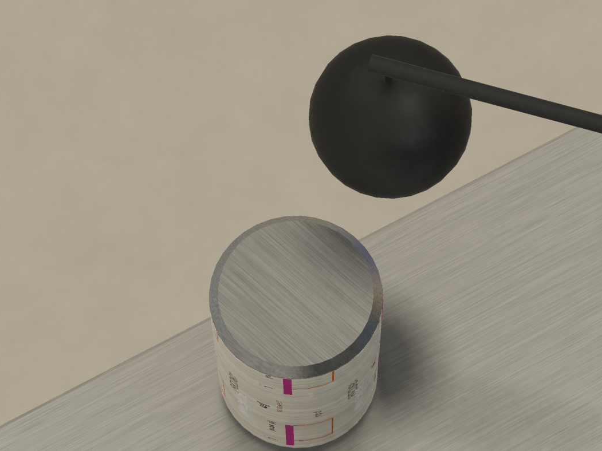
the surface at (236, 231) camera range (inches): 72.8
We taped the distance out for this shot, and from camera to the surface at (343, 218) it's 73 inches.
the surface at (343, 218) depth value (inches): 73
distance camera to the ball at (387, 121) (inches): 34.8
